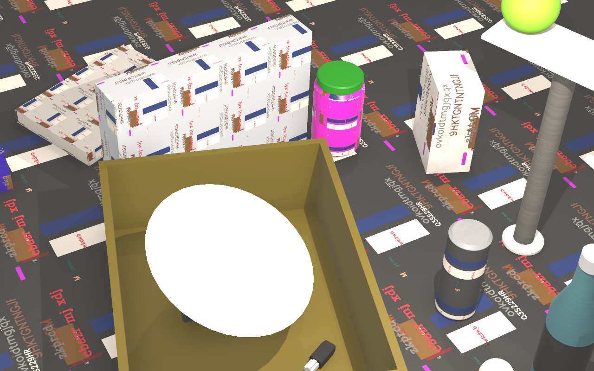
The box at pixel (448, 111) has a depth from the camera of 144 cm.
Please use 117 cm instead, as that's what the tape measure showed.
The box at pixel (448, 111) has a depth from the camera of 117 cm.
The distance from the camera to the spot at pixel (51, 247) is 112 cm.
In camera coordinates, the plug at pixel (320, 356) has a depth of 100 cm.
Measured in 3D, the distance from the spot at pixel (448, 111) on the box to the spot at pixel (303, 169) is 18 cm.
